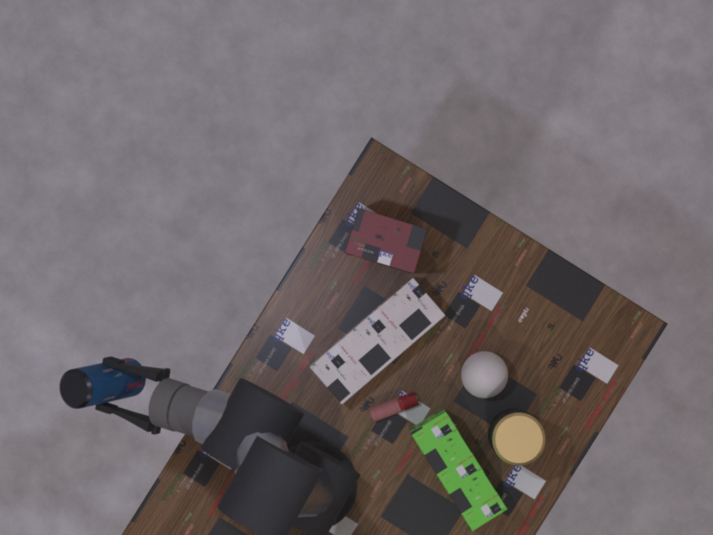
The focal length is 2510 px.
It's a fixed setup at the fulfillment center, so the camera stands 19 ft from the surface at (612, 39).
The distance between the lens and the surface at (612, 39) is 19 ft.
